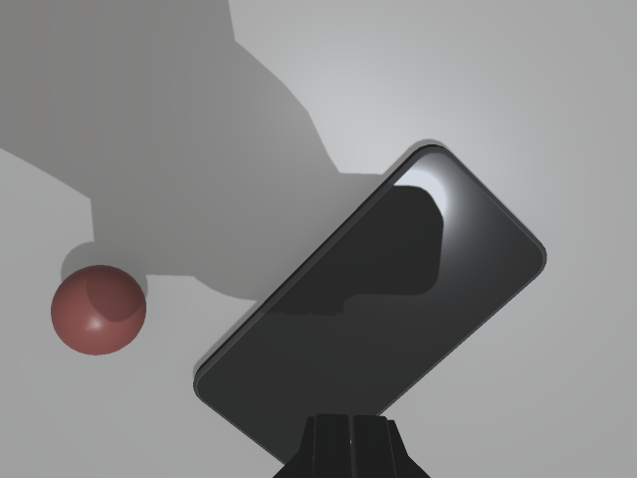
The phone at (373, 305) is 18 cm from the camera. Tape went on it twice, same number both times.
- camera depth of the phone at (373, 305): 18 cm
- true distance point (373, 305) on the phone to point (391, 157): 4 cm
